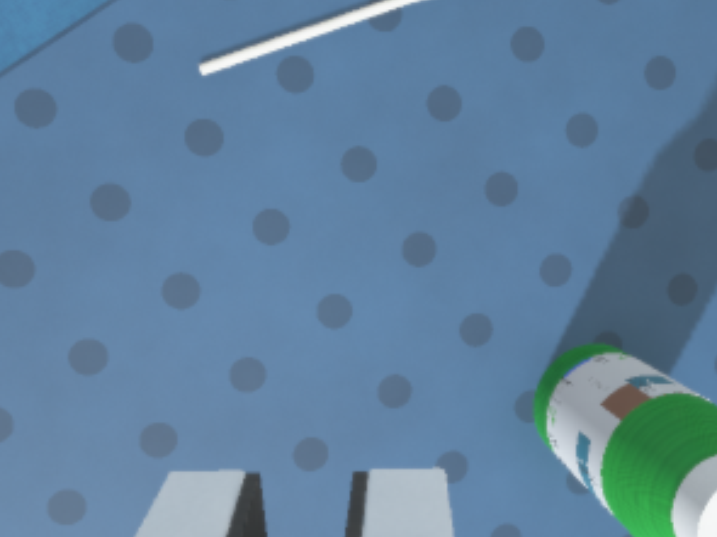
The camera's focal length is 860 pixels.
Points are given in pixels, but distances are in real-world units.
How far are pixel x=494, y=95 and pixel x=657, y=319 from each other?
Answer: 0.102 meters
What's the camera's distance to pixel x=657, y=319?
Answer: 0.307 meters
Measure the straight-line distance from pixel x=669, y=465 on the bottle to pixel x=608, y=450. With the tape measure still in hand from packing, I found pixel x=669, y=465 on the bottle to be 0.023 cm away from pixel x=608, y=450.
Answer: About 0.023 meters, going by the photo. Is 0.023 cm a typo?
